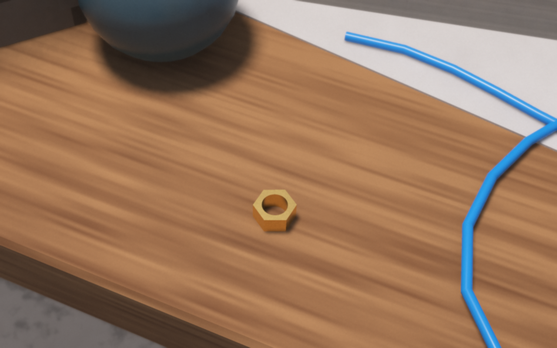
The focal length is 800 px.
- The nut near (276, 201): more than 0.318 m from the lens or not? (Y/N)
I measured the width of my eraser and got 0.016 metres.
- N.
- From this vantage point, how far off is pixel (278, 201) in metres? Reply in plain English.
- I'd say 0.275 m.
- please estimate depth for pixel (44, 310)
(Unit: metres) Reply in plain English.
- Pixel (44, 310) sits about 1.054 m away.
